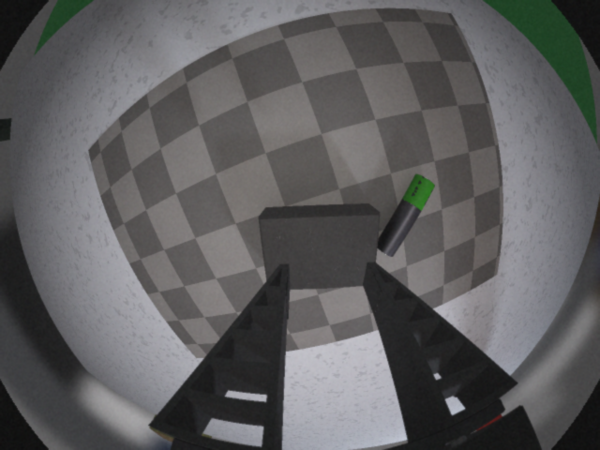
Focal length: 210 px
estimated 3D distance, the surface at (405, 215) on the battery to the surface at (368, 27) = 155 millimeters
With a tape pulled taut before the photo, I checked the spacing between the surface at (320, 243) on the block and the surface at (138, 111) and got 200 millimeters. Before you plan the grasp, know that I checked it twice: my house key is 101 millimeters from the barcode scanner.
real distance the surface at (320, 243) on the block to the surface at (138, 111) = 200 millimeters
